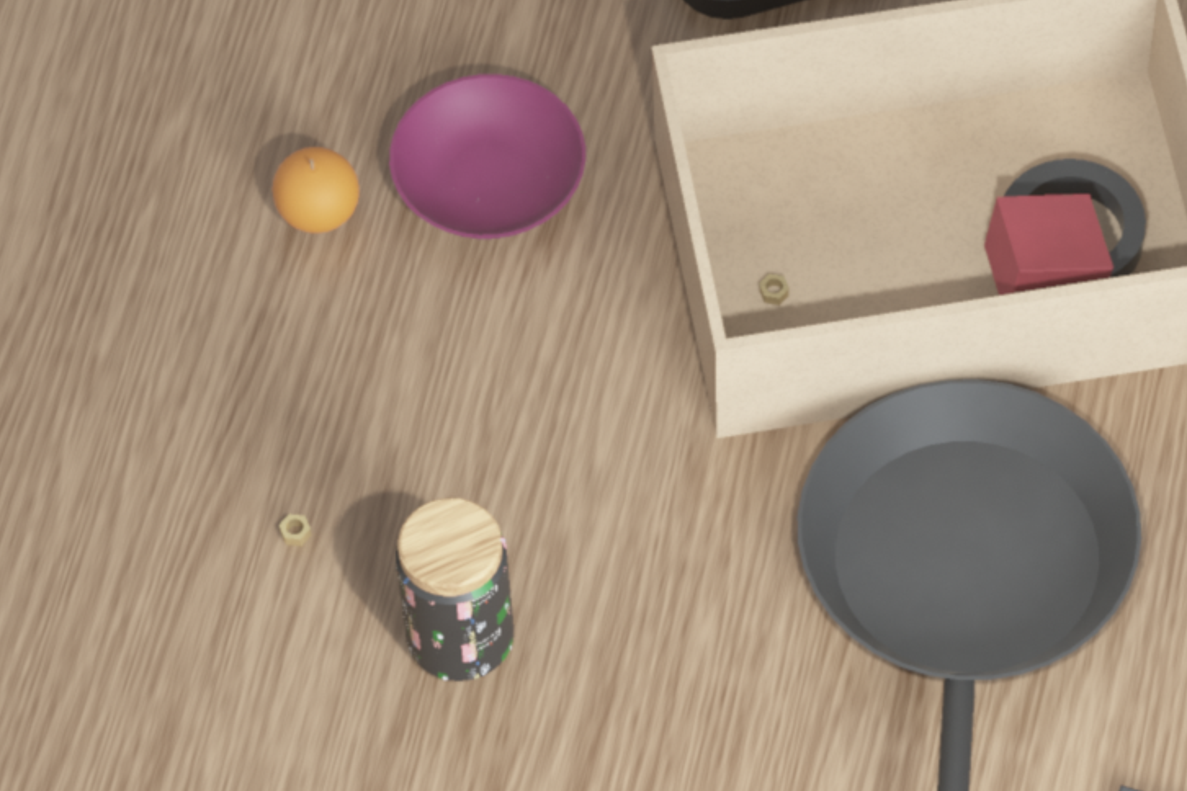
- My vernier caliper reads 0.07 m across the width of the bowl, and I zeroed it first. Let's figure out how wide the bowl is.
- 0.07 m
